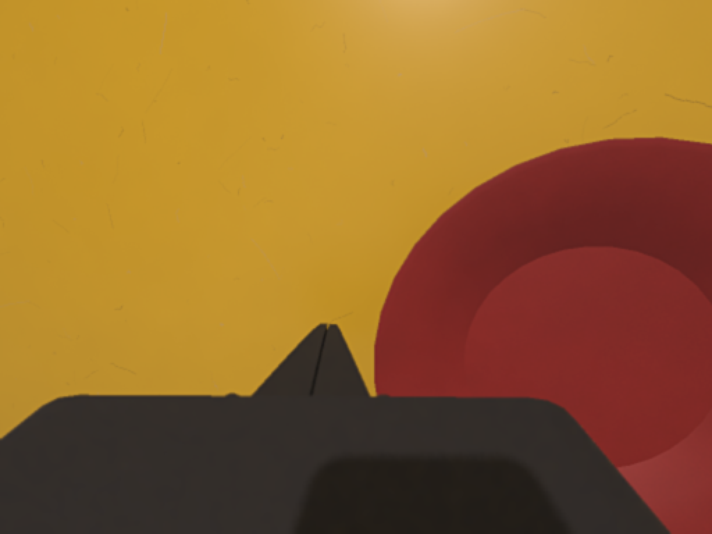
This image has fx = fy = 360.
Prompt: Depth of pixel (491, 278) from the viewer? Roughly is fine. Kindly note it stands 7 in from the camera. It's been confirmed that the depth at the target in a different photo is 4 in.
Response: 7 in

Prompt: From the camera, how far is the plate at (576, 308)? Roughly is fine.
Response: approximately 7 in

